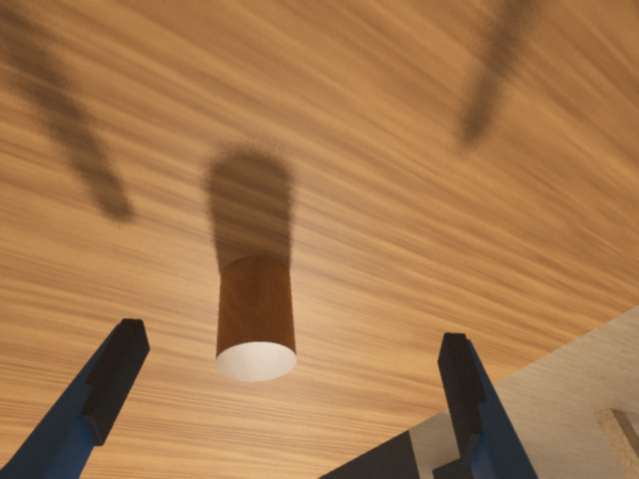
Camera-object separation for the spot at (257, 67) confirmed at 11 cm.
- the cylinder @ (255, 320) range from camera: 14.2 cm.
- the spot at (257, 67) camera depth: 11 cm.
